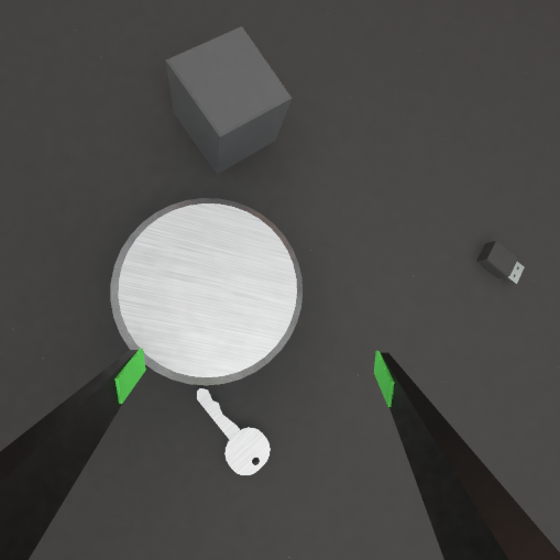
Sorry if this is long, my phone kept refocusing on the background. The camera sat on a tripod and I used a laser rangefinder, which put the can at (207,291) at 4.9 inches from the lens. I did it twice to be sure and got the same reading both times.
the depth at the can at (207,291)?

4.9 inches

